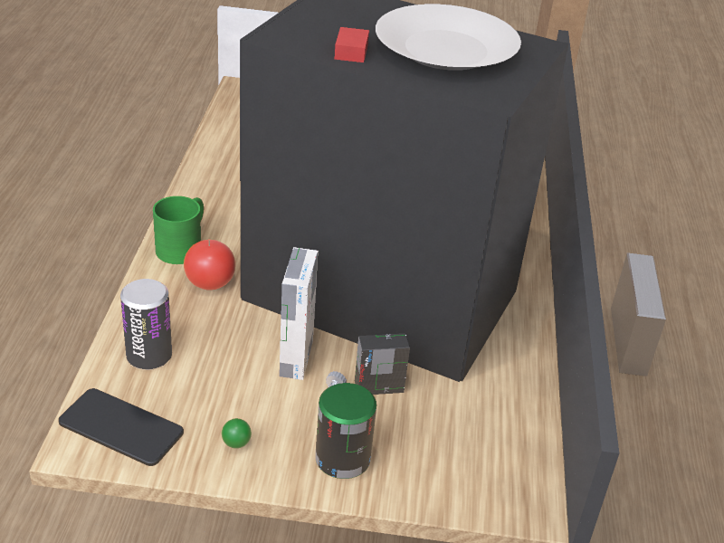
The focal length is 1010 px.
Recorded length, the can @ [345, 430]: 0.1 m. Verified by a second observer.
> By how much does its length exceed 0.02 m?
0.08 m
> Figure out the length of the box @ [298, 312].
0.15 m
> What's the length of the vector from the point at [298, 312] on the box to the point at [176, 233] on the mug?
0.26 m
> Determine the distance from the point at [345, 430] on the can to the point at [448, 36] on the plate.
0.44 m
